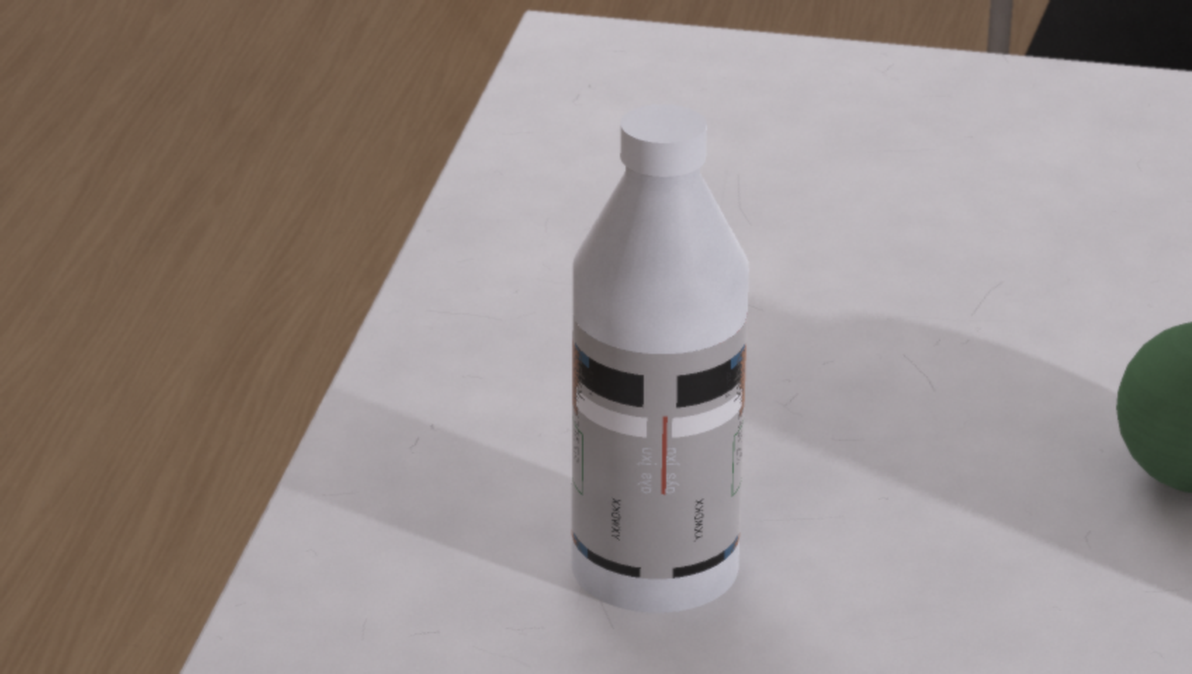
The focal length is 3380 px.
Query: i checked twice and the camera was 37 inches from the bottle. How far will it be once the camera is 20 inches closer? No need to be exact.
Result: 17 inches.
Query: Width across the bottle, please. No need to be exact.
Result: Approximately 2 inches.
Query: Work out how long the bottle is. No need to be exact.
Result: Approximately 6 inches.
